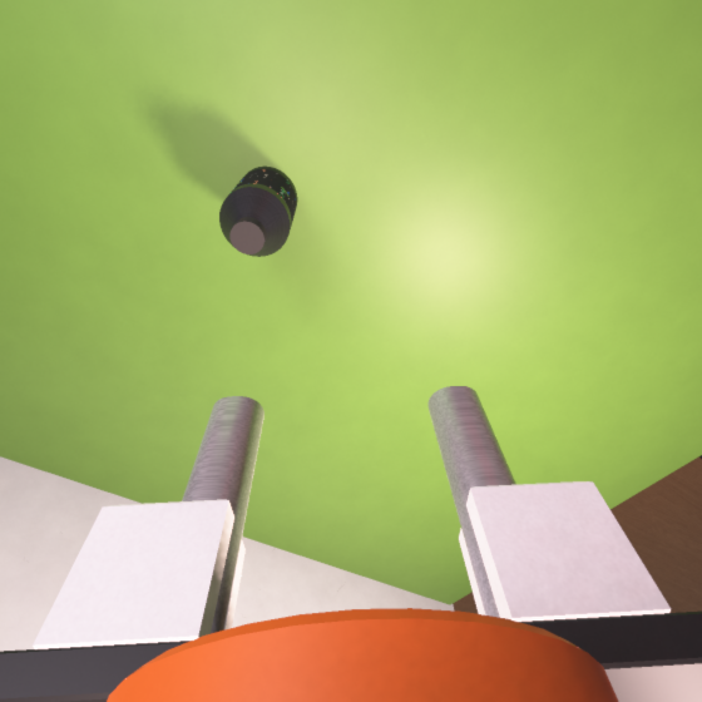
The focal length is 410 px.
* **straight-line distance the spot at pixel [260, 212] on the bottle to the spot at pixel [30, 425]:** 58.2 cm.
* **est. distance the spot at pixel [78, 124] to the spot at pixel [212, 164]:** 13.7 cm.
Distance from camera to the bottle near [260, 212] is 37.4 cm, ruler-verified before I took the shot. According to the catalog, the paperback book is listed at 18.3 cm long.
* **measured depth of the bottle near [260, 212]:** 37.4 cm.
